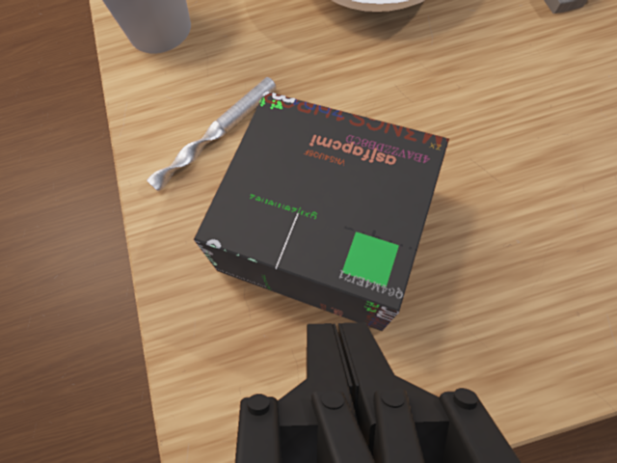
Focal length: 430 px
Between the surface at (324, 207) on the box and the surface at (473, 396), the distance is 12 centimetres.
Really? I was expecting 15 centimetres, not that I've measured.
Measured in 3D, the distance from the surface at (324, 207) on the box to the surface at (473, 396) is 12 centimetres.
